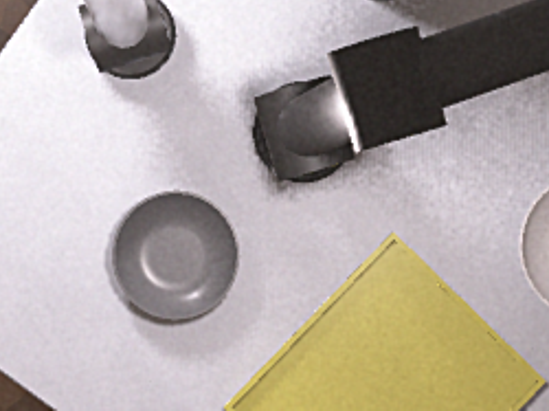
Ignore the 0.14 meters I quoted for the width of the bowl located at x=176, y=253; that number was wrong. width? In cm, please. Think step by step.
Distance ≈ 337.3 cm
Endpoints: (113, 254), (238, 254)
Apparent size = 238 − 113 = 125 px
Focal length ≈ 3360 px
Real size = distance × apparent size / focal length = 337.3 × 125 / 3360 = 12.5 cm
